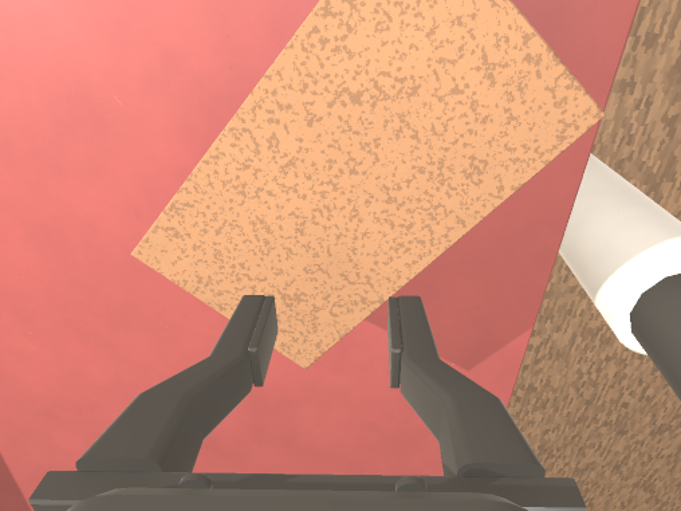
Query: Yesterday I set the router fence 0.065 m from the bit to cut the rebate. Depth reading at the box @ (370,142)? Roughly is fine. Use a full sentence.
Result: The camera sees the box @ (370,142) at a depth of 0.2 m.
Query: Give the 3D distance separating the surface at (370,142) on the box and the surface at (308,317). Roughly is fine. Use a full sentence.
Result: The straight-line distance between the surface at (370,142) on the box and the surface at (308,317) is 0.11 m.
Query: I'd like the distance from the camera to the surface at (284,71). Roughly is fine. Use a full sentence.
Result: Seen from the camera, the surface at (284,71) lies at a depth of 0.19 m.
